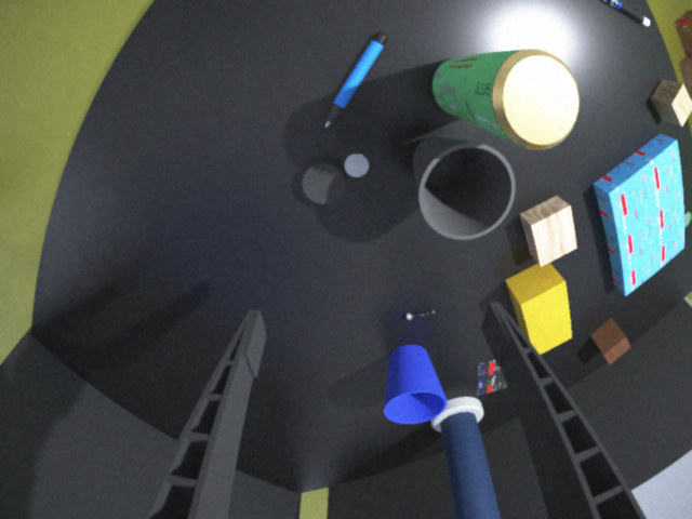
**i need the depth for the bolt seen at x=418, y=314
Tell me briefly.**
Close to 14.2 inches.

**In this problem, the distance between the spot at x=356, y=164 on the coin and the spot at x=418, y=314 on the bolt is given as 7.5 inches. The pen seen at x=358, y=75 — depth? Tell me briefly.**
The depth is 9.2 inches.

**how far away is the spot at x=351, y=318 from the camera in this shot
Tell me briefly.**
15.1 inches.

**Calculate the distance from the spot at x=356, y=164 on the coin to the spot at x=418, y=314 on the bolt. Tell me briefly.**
Based on your figure, 7.5 inches.

